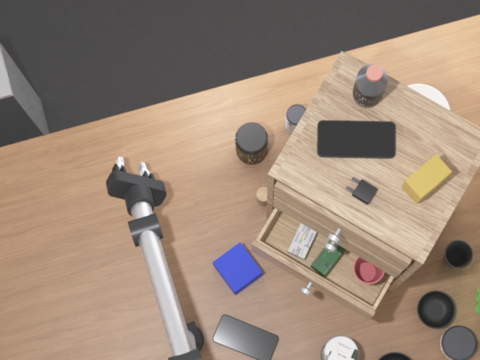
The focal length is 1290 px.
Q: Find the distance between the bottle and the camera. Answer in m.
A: About 2.49 m
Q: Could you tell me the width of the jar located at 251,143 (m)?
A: About 0.08 m
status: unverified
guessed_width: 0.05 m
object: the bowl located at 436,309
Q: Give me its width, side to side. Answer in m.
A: About 0.09 m
